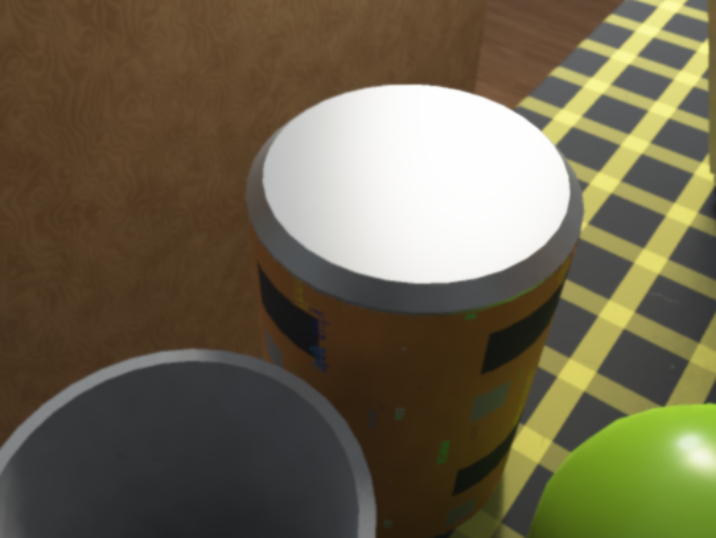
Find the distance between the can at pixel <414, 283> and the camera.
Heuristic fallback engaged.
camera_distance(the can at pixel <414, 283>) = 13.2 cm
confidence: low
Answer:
Around 14.4 cm
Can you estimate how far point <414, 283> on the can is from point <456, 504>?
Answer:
Around 9.1 cm
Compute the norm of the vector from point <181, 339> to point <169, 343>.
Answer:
Around 1.2 cm
